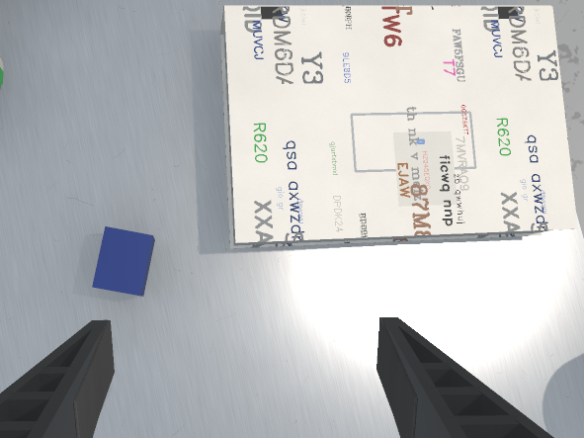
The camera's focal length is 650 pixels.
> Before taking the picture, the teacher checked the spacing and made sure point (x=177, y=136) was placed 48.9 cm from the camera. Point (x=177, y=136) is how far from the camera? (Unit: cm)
48.9 cm
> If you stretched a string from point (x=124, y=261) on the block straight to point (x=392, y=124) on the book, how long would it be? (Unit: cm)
21.1 cm
